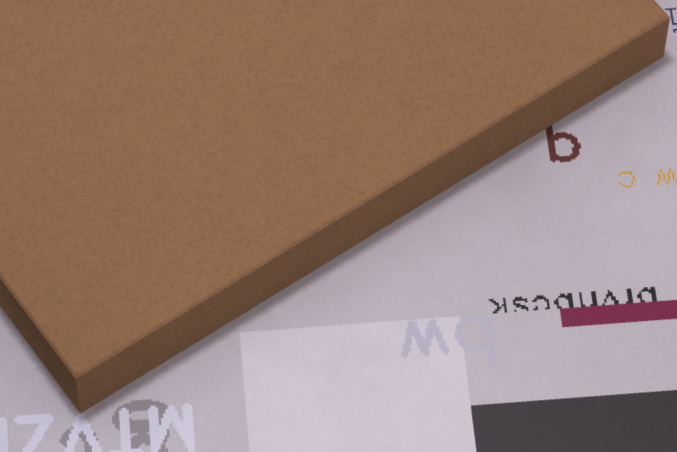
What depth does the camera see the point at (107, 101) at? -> 980 millimeters
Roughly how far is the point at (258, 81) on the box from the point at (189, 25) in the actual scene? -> 29 millimeters
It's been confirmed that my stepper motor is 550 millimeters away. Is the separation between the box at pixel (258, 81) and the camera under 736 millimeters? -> no
